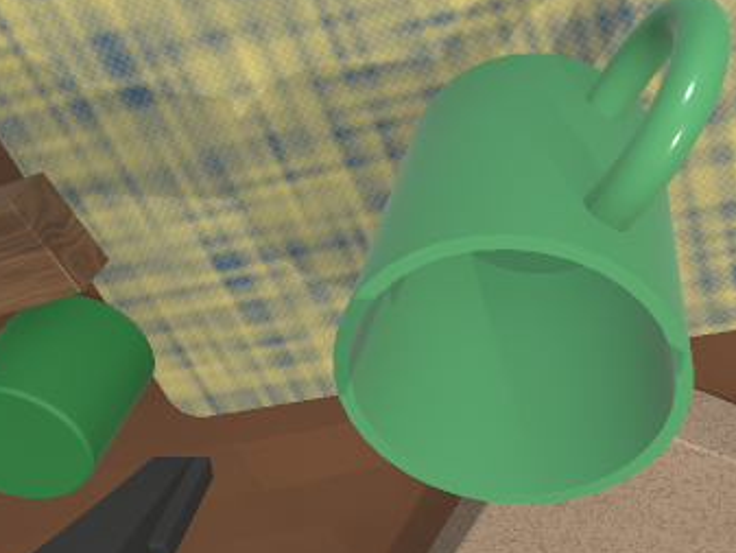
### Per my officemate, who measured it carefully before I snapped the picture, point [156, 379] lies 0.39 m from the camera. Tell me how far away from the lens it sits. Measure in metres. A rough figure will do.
0.39

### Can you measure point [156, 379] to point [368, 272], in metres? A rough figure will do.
0.21

